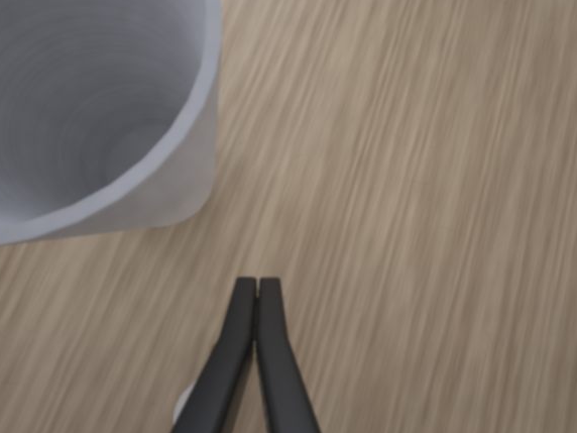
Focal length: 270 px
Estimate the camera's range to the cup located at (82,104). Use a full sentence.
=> The depth of the cup located at (82,104) is 4.5 in.
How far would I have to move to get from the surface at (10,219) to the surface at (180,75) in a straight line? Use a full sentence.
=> Measured point to point, the surface at (10,219) and the surface at (180,75) are 3 in apart.
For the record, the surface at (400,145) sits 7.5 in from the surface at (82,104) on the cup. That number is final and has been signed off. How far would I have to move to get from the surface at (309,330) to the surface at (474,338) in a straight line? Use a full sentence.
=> Taking depth into account, the surface at (309,330) and the surface at (474,338) are 4.4 in apart.
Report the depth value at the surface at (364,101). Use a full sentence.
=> In camera coordinates, the surface at (364,101) has a depth of 7.5 in.
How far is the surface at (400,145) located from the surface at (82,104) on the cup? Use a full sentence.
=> Measured in 3D, the distance from the surface at (82,104) on the cup to the surface at (400,145) is 7.5 in.
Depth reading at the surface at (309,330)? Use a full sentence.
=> The z-distance from the camera to the surface at (309,330) is 6.5 in.
